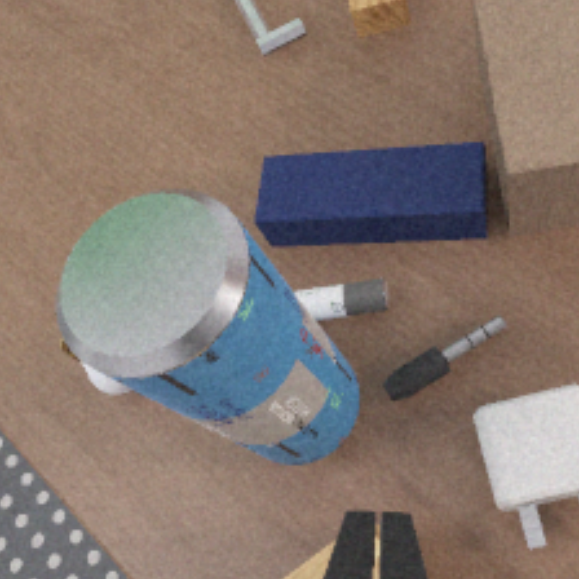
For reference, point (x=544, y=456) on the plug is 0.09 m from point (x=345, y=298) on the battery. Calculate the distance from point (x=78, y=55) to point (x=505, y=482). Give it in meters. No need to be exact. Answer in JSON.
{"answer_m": 0.3}
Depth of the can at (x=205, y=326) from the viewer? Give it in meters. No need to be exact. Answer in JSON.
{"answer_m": 0.14}
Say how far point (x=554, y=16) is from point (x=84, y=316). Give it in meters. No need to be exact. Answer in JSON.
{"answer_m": 0.19}
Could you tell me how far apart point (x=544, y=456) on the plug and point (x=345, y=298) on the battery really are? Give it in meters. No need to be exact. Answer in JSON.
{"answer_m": 0.09}
